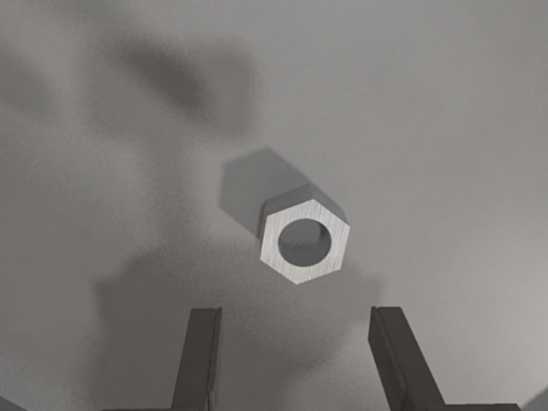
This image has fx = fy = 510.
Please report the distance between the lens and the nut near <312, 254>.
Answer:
165 mm
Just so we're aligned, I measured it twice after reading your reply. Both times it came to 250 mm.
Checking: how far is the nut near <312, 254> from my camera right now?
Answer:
250 mm
